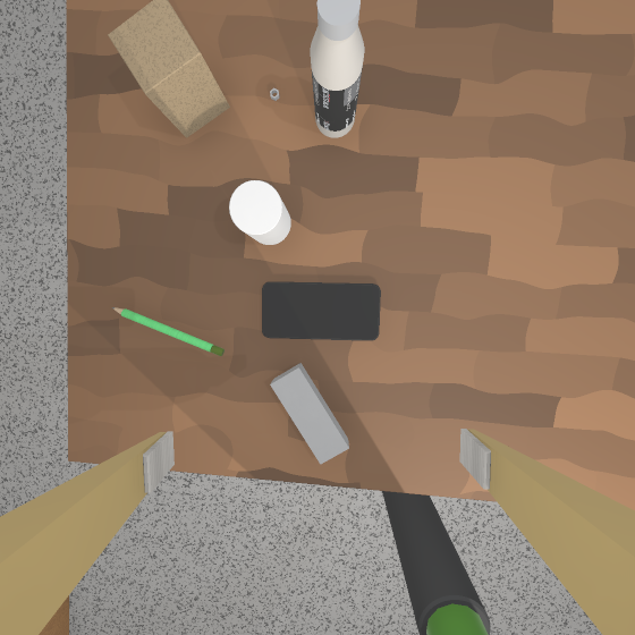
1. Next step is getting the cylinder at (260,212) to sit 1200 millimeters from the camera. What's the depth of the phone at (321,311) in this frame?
Maybe 363 millimeters.
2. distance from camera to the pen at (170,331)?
It's 371 millimeters away.
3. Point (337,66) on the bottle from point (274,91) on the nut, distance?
Looks like 134 millimeters.
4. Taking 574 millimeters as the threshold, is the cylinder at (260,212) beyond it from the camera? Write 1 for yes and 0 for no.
0
